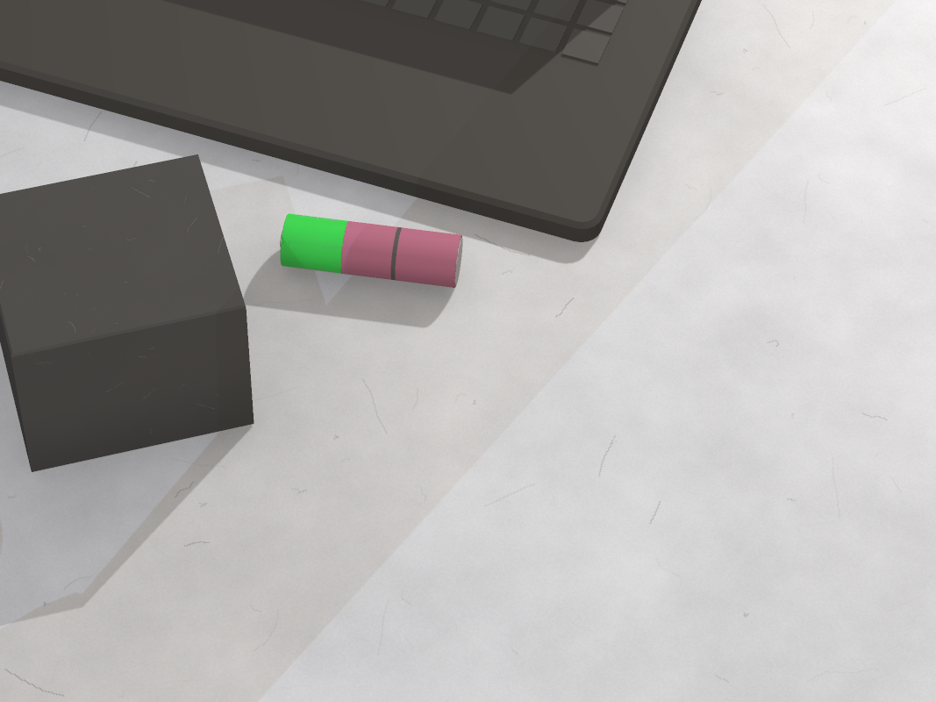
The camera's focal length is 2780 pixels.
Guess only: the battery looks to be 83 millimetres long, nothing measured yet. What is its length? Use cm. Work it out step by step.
Distance from the camera ≈ 108.8 cm
Endpoints: (280, 239), (461, 261)
Size in the image = √((461 - 280)² + (261 - 239)²) = 182 px
True size = distance from the camera × size in the image / focal length = 108.8 × 182 / 2780 = 7.1 cm
